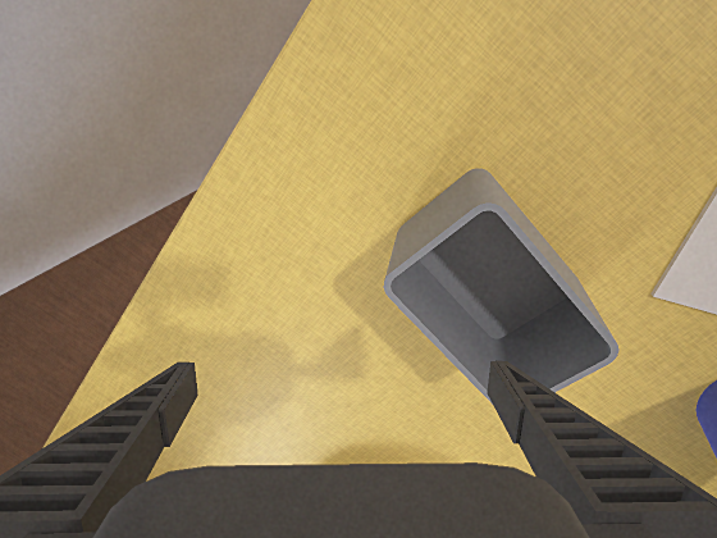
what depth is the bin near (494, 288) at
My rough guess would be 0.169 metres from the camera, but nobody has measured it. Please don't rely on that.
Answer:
It's about 0.271 metres away.
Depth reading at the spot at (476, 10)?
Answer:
About 0.216 metres from the camera.
